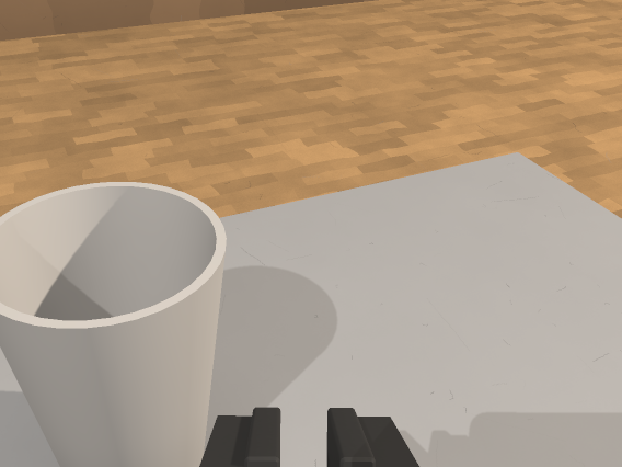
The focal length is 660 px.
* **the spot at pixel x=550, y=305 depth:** 335 millimetres
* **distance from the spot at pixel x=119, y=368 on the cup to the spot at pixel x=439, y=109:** 410 millimetres
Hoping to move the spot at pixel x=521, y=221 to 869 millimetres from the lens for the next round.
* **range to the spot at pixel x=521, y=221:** 398 millimetres
